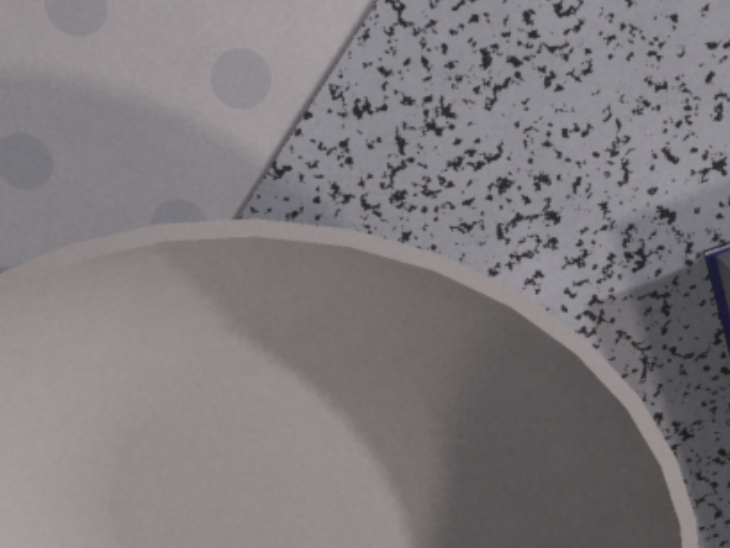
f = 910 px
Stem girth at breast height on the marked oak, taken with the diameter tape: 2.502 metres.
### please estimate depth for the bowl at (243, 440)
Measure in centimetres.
20.4

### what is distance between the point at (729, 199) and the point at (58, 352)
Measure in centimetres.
14.1

